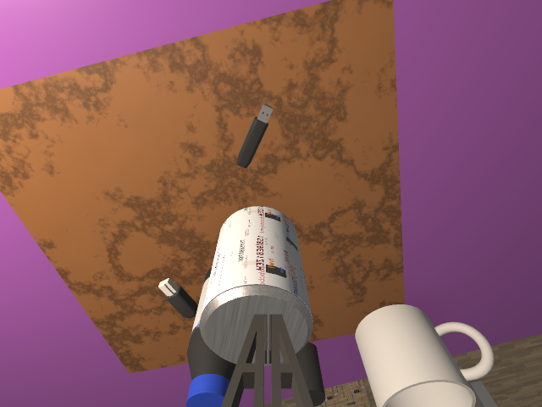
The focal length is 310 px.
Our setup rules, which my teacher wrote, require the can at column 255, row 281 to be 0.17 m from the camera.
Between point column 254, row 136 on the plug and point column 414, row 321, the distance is 0.25 m.
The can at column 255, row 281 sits 0.19 m from the camera.
